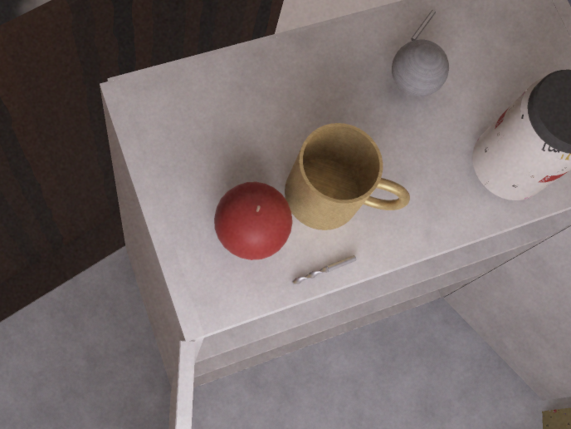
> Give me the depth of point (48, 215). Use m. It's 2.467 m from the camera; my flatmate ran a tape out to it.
I'll go with the given 2.467 m.
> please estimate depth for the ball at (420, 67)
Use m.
0.977 m.
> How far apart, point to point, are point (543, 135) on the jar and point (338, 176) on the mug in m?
It comes to 0.249 m.
